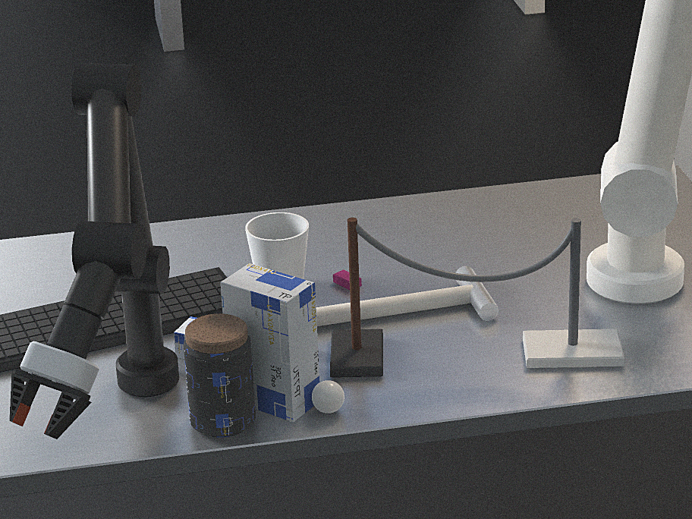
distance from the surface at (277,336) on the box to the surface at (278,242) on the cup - 0.9 ft
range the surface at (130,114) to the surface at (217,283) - 1.6 ft
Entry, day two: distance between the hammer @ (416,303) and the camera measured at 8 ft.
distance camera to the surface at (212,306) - 8.1 ft
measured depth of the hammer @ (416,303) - 8 ft
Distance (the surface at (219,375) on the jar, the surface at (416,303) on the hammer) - 1.3 ft
